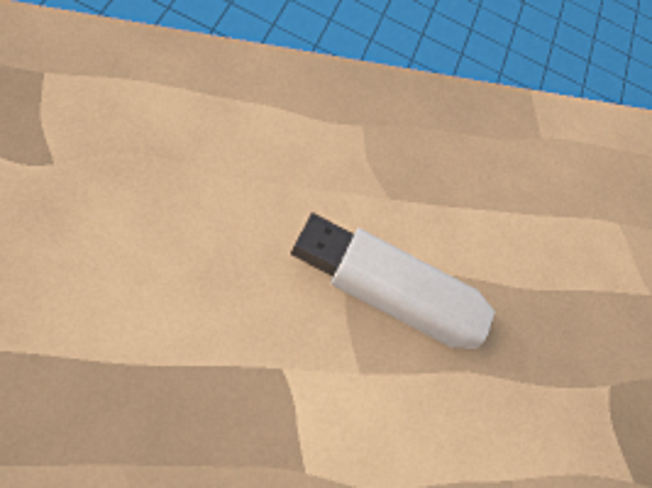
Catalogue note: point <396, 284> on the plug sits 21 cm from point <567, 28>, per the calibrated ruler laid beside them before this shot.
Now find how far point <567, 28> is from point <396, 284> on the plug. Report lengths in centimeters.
21 cm
